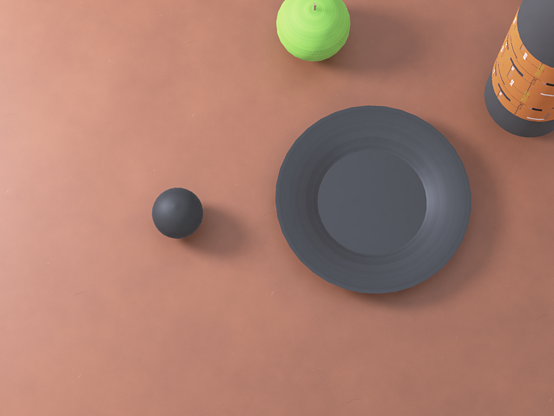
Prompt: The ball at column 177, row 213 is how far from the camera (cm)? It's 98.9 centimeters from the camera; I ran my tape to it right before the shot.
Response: 98.9

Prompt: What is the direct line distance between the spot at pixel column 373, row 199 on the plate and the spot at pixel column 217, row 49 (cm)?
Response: 19.4

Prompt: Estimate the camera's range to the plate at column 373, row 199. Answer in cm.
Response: 103.2

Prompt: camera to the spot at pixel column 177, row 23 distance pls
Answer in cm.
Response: 108.1

